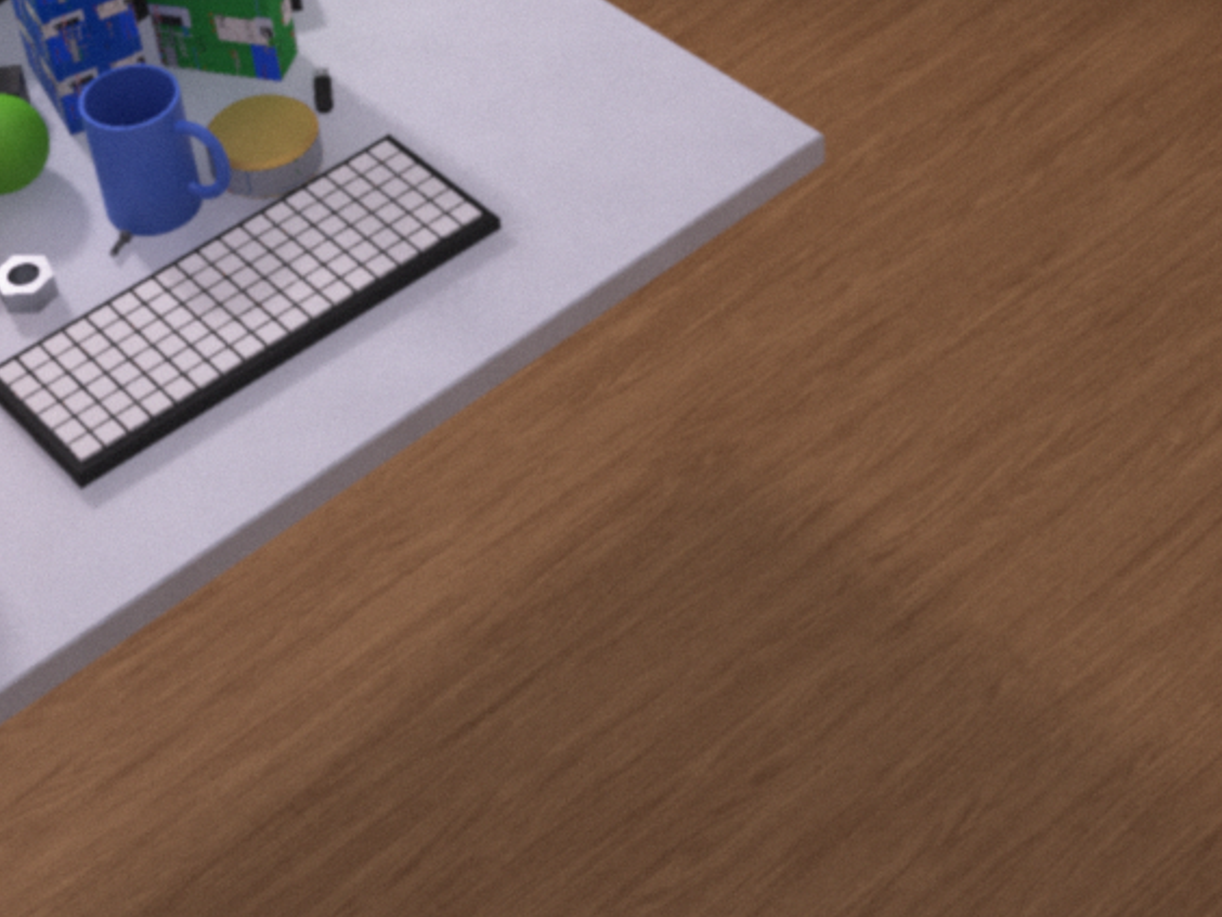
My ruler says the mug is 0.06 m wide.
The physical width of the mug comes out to 0.06 m.
